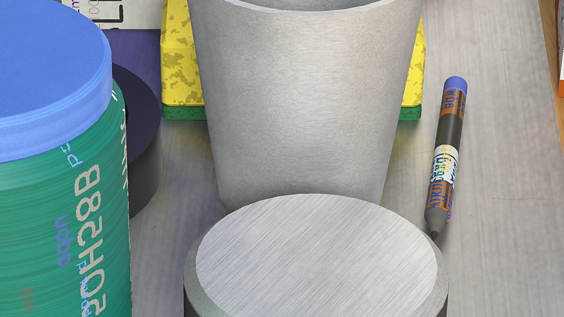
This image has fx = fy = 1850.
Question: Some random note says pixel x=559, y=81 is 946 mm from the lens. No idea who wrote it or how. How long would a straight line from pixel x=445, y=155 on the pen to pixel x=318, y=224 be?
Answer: 98 mm

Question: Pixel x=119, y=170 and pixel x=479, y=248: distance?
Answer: 168 mm

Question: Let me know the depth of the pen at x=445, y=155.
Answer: 689 mm

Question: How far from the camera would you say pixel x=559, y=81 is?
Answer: 743 mm

